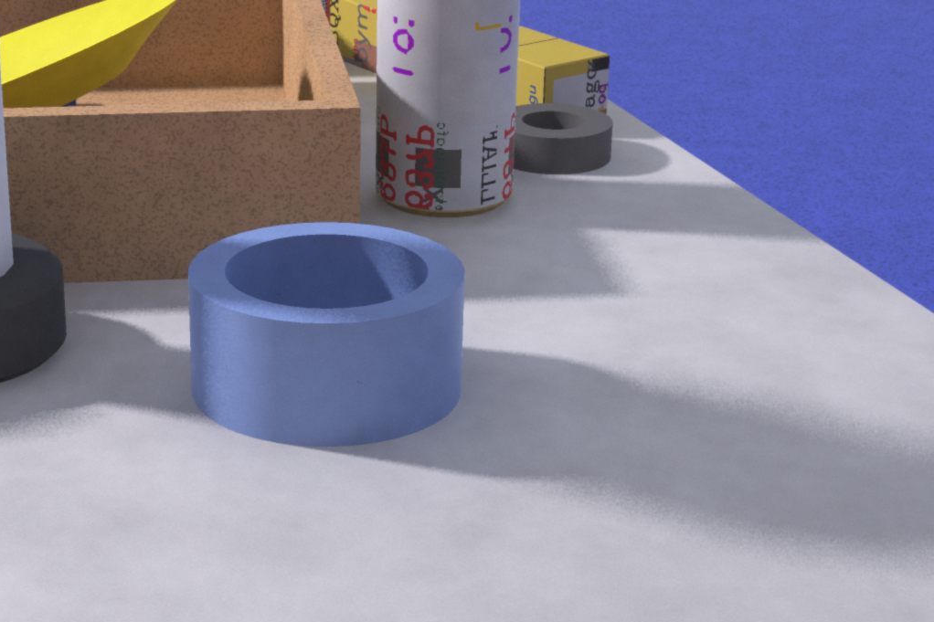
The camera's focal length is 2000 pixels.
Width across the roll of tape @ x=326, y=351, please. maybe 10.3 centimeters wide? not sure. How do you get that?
Depth ≈ 73.4 cm
Endpoints: (190, 334), (461, 334)
Span in the image = 461 - 190 = 271 px
Real span = depth × span in the image / focal length = 73.4 × 271 / 2000 = 9.9 cm
